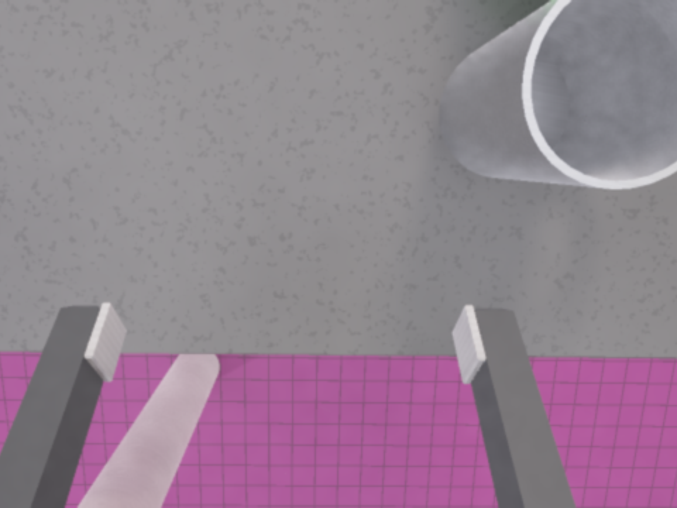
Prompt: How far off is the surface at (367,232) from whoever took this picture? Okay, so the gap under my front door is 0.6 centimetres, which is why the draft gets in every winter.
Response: 28.6 centimetres

